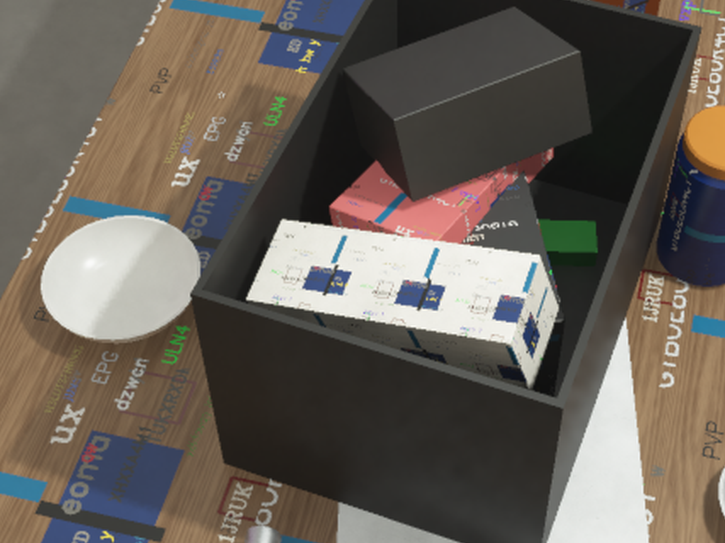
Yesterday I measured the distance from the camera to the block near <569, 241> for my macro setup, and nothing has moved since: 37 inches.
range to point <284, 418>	31 inches
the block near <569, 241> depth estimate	37 inches
